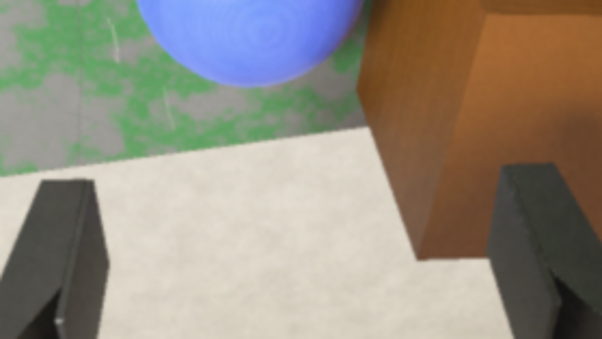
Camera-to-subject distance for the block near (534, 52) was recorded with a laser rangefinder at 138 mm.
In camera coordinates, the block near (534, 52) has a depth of 138 mm.
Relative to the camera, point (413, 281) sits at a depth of 1264 mm.
